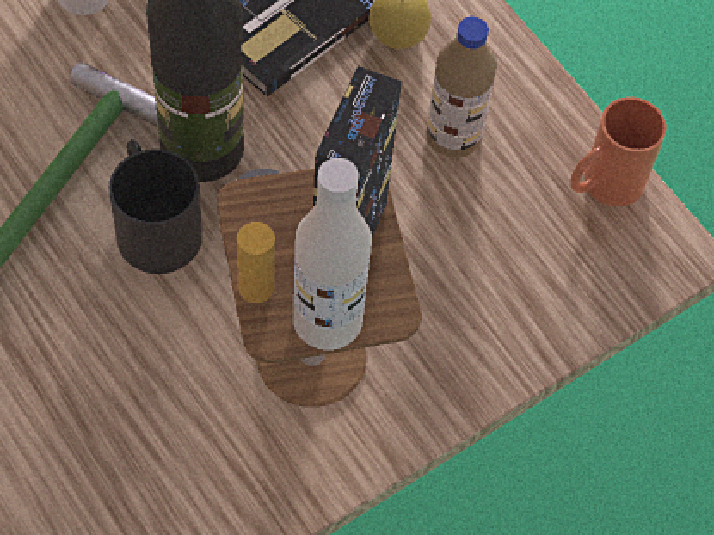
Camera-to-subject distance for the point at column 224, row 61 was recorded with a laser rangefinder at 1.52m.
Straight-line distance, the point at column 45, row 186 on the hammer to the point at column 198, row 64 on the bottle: 0.24m.
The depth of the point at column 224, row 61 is 1.52m.
